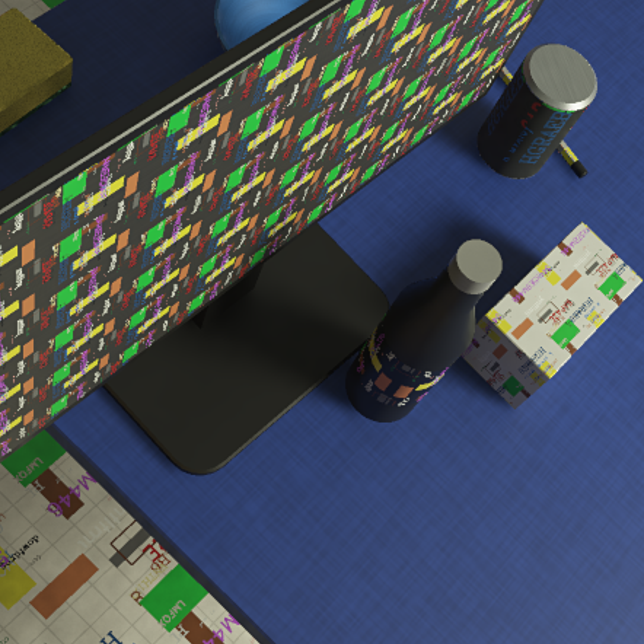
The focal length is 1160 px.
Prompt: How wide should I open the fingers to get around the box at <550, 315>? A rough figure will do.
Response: 0.07 meters

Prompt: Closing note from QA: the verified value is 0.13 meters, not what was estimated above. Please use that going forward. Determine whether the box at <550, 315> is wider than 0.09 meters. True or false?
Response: true

